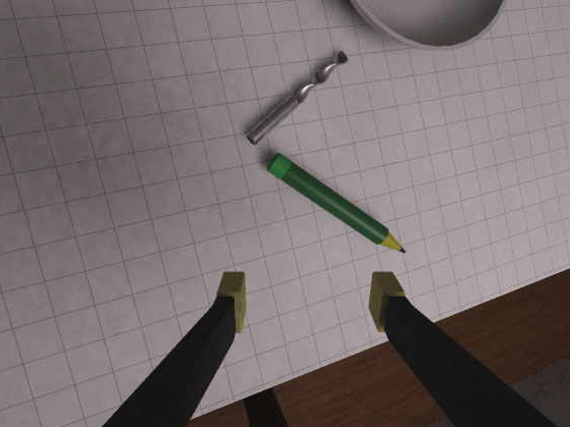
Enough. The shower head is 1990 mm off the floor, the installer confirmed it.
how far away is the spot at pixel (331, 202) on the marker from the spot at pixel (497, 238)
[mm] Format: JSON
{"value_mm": 154}
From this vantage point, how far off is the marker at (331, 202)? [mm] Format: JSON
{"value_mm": 210}
